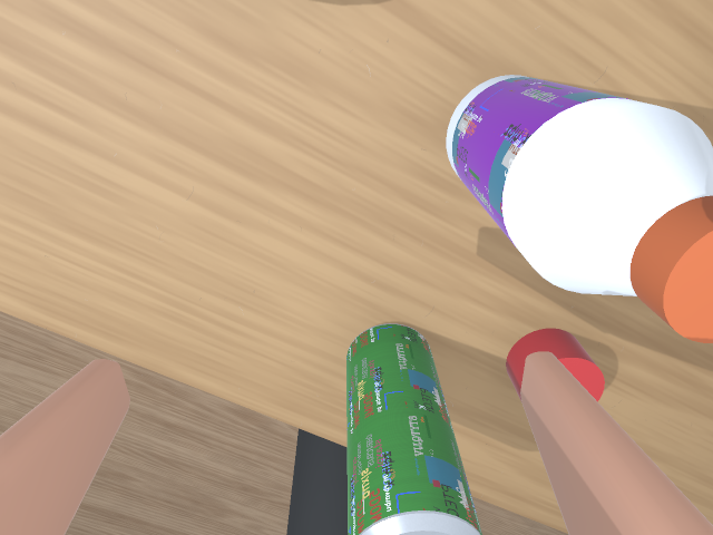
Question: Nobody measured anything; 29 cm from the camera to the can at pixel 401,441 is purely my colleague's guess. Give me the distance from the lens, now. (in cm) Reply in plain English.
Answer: Close to 20.2 centimetres.

